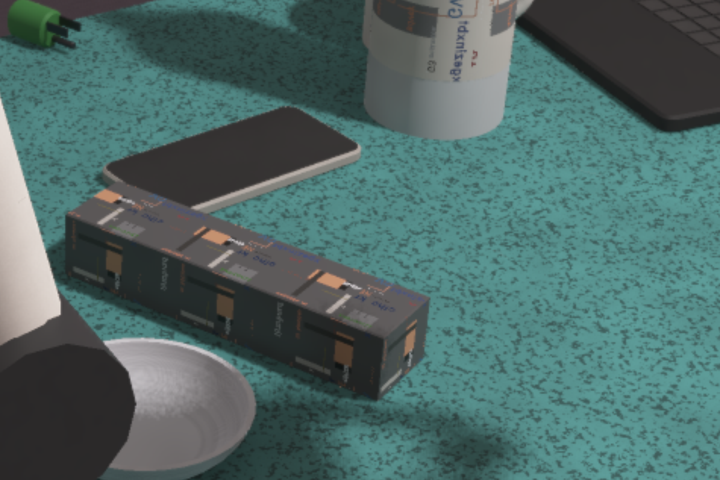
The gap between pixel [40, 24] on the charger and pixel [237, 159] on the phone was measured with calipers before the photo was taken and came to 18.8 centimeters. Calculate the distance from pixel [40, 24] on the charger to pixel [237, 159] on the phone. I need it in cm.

18.8 centimeters

